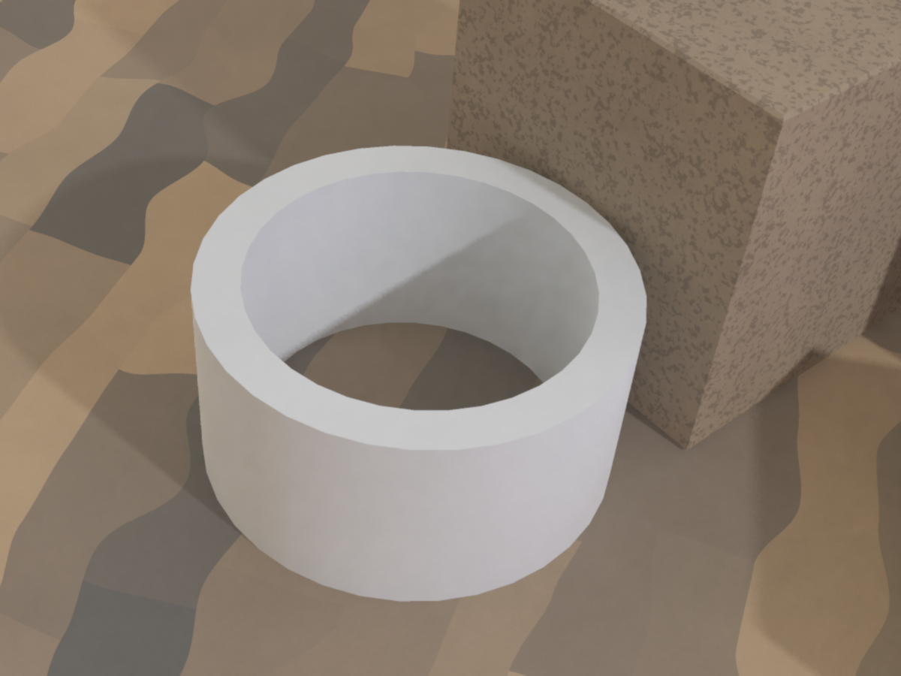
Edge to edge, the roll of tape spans 9 centimetres.
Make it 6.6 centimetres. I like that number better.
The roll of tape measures 9 centimetres across.
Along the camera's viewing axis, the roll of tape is 25.6 centimetres out.
